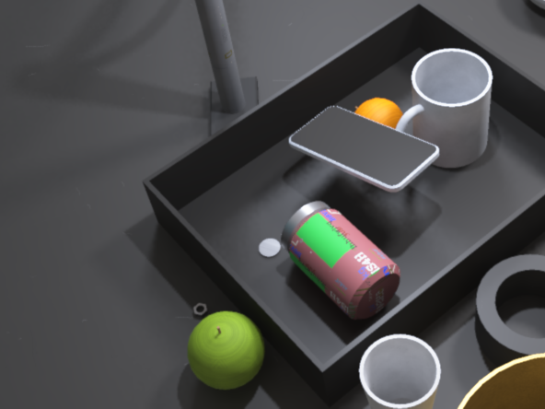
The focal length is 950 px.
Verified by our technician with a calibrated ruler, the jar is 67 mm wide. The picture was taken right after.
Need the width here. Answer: 67 mm.
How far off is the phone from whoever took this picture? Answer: 1005 mm.
